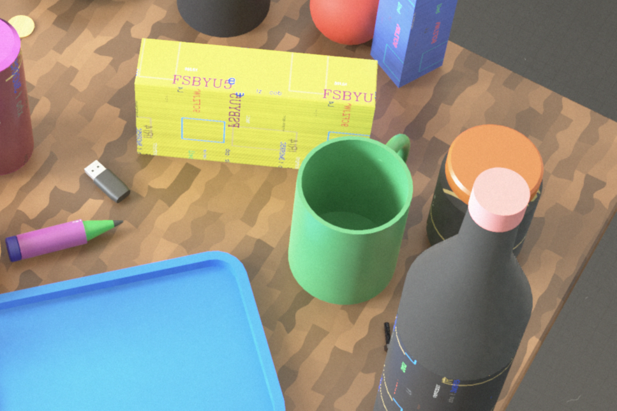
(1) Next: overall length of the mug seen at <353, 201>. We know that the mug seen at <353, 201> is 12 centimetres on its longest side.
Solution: 12 centimetres
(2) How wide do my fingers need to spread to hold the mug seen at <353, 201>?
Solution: 7.4 centimetres
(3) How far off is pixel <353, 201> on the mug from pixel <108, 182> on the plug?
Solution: 17.7 centimetres
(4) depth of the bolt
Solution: 107.7 centimetres
